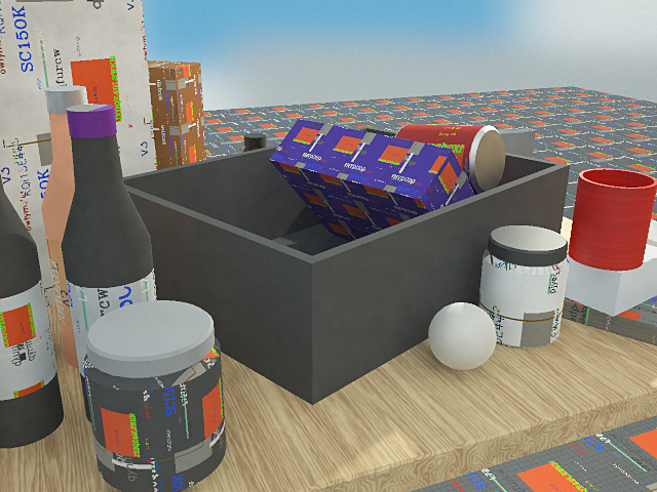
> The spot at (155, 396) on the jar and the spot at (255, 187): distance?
44.3 centimeters
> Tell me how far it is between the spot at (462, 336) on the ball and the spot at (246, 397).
17.9 centimeters
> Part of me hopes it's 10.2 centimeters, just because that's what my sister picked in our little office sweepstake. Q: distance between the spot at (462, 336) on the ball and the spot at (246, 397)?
17.9 centimeters
